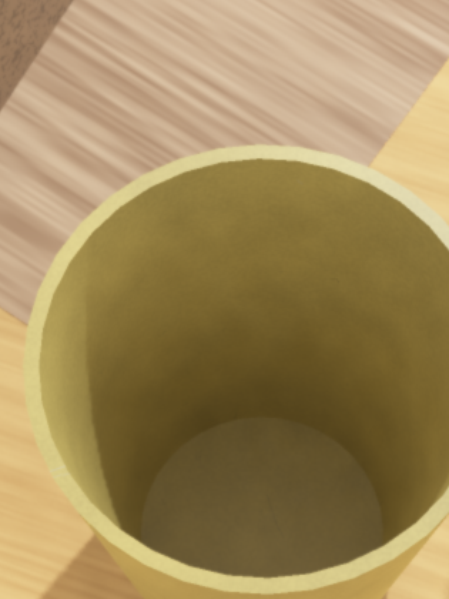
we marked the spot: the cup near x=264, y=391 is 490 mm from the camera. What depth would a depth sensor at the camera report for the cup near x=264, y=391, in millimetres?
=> 490
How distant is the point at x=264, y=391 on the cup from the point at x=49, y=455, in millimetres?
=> 113
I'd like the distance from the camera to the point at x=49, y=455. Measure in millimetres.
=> 385
